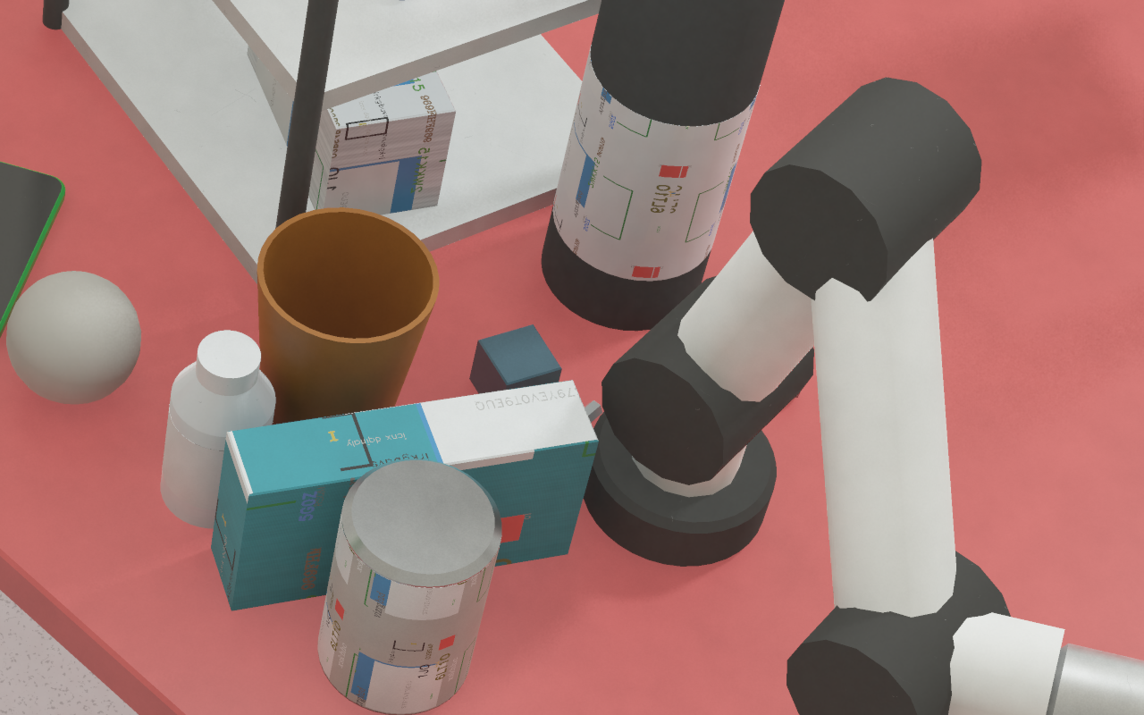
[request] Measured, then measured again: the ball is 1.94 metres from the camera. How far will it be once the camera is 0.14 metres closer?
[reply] 1.8 metres
